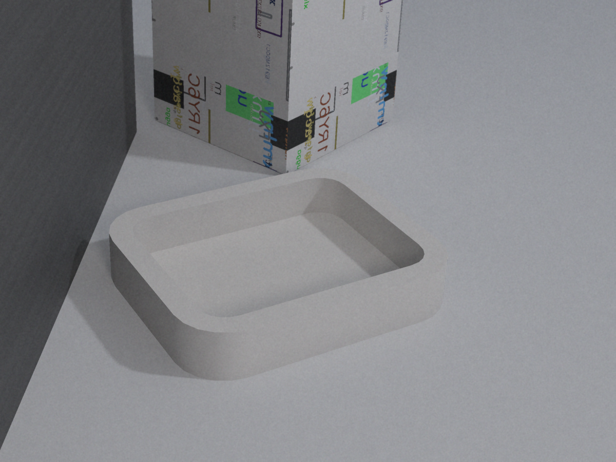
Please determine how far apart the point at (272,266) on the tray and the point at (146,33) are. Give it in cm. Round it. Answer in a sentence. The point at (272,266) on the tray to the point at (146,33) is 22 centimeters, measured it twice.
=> No need to estimate: it's 22 centimeters.
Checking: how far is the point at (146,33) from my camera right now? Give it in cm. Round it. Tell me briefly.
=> Depth: 55 centimeters.
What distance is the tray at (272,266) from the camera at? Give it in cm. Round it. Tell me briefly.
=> Depth: 37 centimeters.
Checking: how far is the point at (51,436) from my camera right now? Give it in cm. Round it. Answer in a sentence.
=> The camera is 30 centimeters from the point at (51,436).
